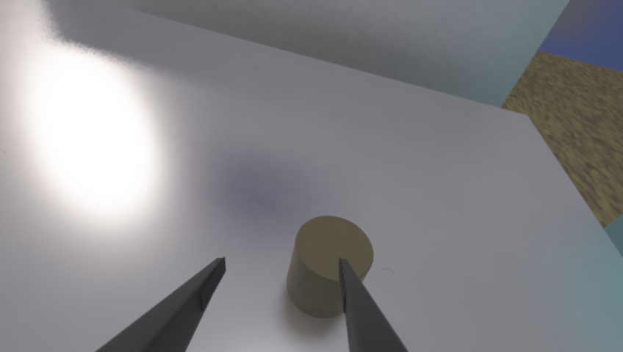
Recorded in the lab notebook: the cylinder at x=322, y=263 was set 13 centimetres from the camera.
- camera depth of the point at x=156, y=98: 26.5 centimetres
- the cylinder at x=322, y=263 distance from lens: 13 centimetres
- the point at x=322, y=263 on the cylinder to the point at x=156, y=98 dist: 21.9 centimetres
